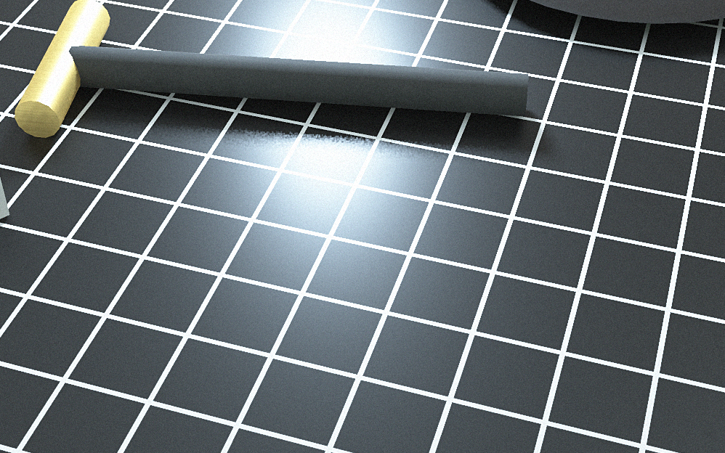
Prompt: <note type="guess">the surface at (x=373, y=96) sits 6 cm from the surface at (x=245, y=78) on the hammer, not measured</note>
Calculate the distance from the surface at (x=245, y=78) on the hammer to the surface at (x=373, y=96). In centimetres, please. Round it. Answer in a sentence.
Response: That's roughly 8 cm.

